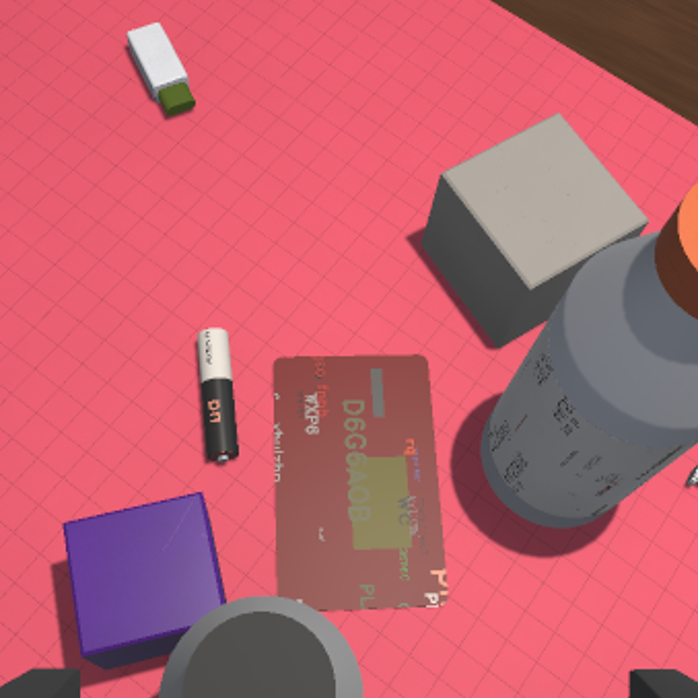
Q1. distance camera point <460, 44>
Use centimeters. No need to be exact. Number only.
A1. 40

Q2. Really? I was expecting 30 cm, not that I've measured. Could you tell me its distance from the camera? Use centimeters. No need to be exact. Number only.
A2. 40

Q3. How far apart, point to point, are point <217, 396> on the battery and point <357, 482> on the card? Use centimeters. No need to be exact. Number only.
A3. 5

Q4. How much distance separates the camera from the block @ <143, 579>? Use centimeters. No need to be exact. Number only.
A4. 26

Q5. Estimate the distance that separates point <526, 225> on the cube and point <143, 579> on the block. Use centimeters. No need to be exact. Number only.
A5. 16

